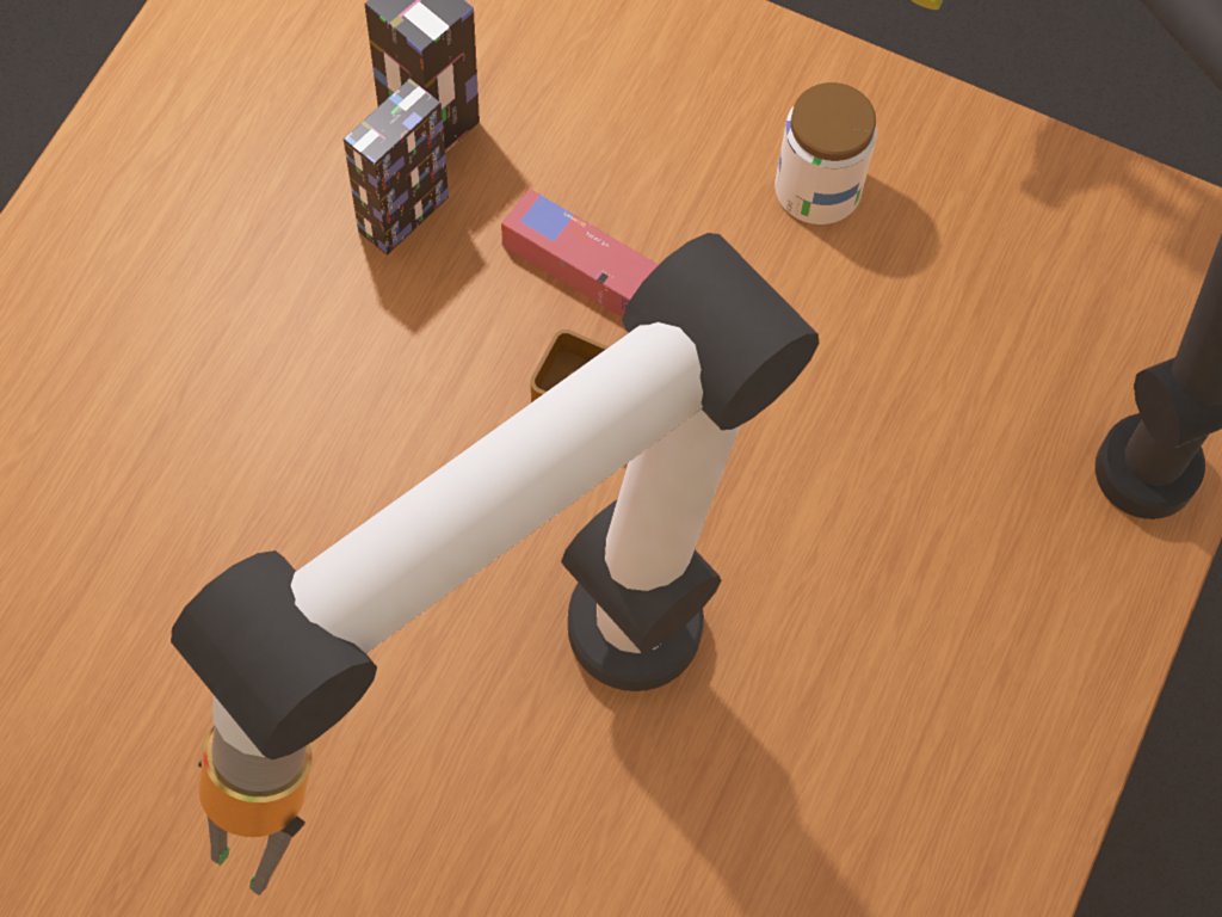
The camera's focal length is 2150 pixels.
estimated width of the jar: 0.08 m
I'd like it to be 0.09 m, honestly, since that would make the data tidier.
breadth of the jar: 0.08 m
